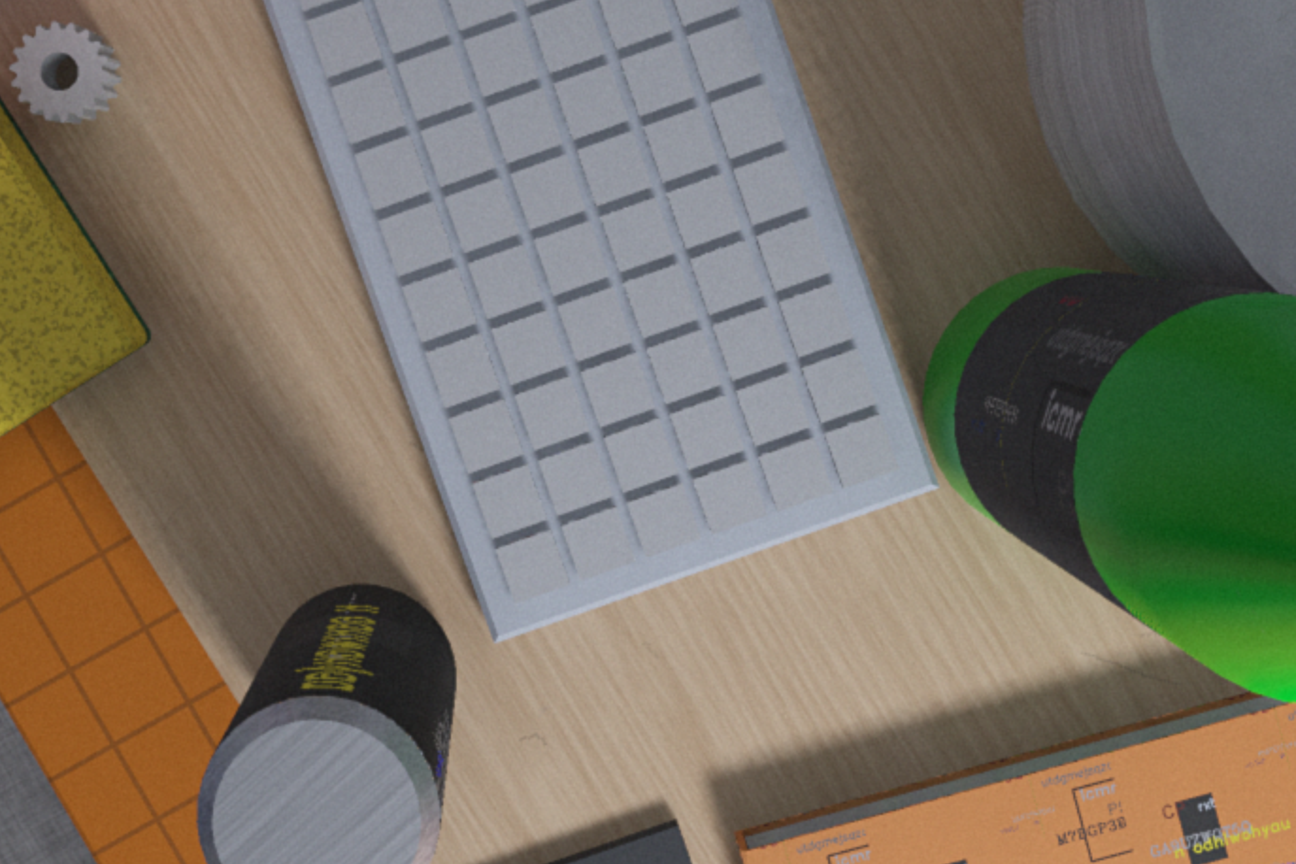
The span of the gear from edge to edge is 1 in.
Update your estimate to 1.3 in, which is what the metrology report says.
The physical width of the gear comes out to 1.3 in.
